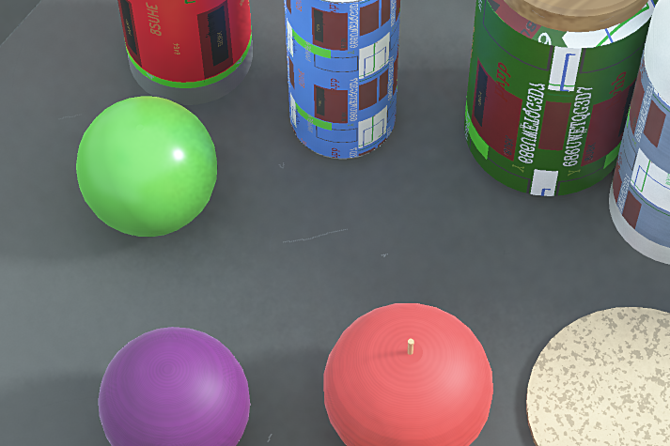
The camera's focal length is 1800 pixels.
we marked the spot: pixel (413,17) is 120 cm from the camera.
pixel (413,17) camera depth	120 cm
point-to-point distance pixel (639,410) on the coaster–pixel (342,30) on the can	28 cm
